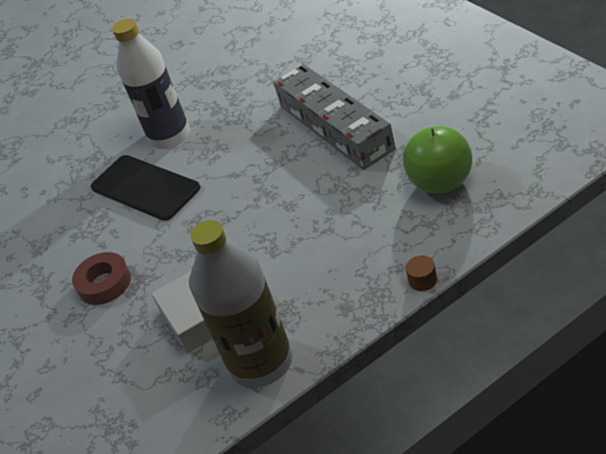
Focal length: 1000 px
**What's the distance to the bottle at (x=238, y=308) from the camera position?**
About 91.5 centimeters.

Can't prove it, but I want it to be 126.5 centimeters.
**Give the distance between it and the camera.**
About 91.5 centimeters.

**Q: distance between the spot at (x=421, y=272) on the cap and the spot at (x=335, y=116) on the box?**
About 26.7 centimeters.

